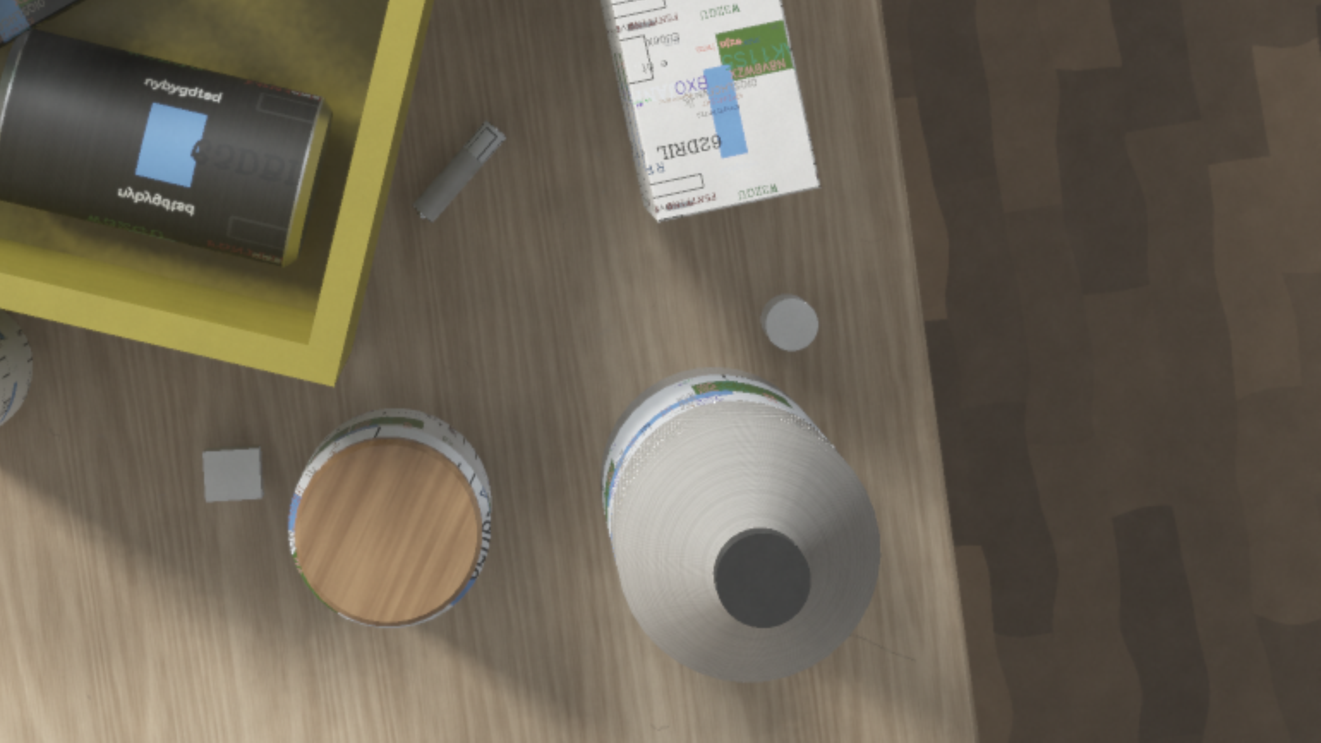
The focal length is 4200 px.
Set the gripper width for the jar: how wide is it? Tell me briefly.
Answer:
Edge to edge, the jar spans 0.07 m.
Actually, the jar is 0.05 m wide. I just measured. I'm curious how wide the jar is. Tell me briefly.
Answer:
The jar has a width of 0.05 m.
